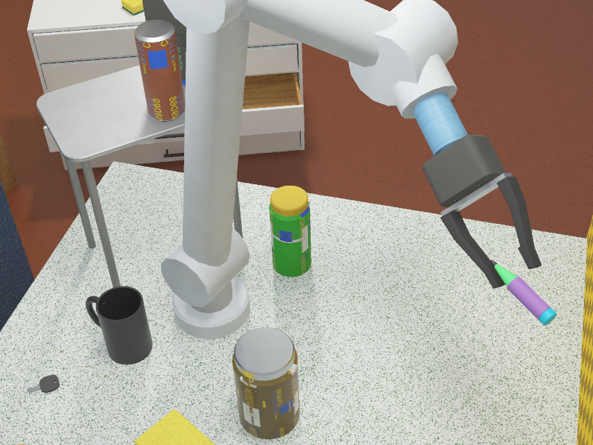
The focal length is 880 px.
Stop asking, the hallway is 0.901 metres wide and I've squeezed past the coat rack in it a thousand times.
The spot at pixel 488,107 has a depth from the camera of 3.131 metres.
